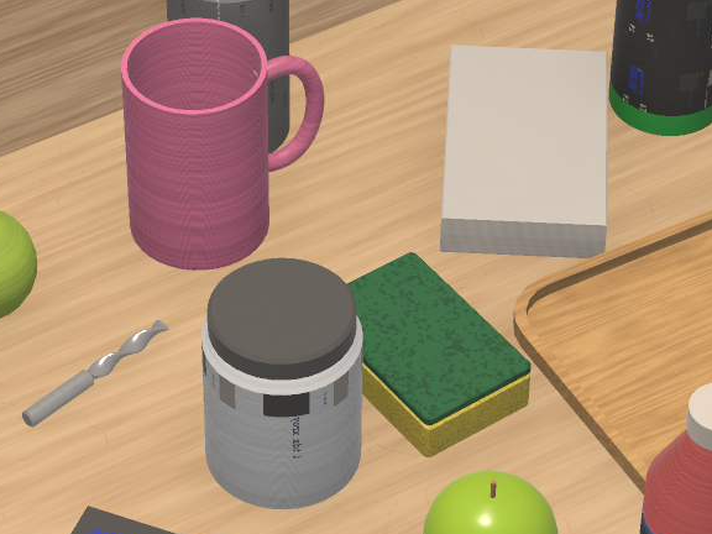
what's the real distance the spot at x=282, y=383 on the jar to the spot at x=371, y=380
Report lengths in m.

Straight line: 0.11 m.

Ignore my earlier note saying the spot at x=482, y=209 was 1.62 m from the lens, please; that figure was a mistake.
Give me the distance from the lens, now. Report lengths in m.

About 1.72 m from the camera.

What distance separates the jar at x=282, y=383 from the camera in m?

Estimated at 1.54 m.

